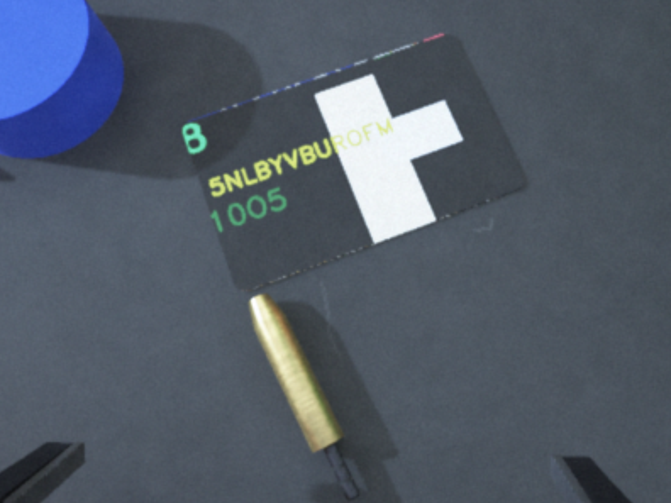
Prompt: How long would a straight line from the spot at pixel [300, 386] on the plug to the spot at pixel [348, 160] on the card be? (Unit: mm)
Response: ~65 millimetres.

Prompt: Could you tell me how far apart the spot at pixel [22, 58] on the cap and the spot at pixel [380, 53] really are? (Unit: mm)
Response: ~97 millimetres.

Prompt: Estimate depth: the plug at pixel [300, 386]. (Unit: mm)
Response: ~146 millimetres.

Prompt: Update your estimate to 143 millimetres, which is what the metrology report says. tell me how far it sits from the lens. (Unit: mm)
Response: 143 millimetres.

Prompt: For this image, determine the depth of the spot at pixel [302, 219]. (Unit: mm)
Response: ~162 millimetres.

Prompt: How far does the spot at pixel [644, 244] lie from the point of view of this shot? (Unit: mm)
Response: ~155 millimetres.

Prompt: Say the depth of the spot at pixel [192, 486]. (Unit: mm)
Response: ~147 millimetres.

